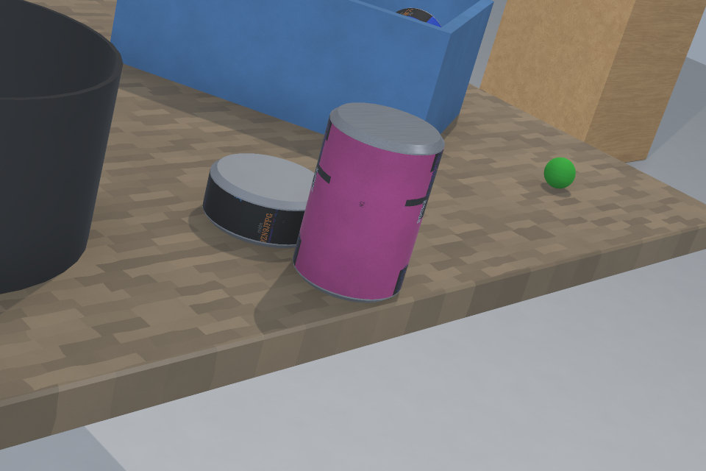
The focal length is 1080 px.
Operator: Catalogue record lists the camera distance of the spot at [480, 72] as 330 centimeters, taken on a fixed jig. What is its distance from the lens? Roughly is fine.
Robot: 330 centimeters.
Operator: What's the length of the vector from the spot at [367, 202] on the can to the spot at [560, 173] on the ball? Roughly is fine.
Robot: 28 centimeters.
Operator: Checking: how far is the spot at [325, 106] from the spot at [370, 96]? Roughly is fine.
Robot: 3 centimeters.
